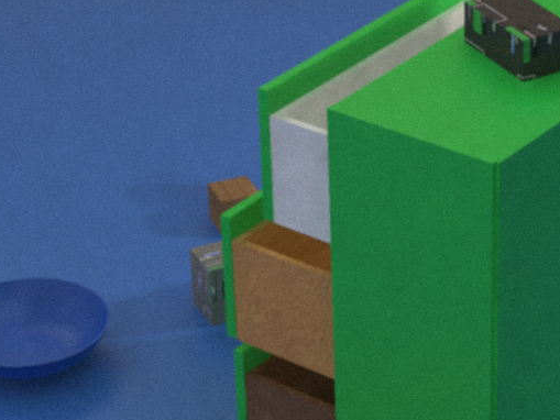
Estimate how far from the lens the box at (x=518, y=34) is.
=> 7.5ft.
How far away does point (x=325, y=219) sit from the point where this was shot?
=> 7.7ft.
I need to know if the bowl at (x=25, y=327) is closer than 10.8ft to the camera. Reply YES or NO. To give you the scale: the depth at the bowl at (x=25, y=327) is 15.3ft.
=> NO.
